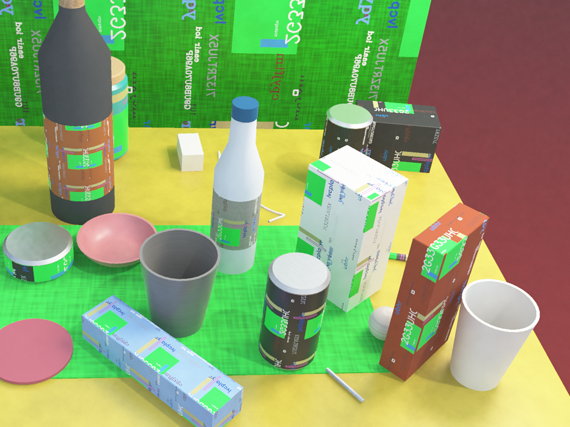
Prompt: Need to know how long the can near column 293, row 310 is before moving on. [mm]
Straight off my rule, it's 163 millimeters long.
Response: 163 millimetres

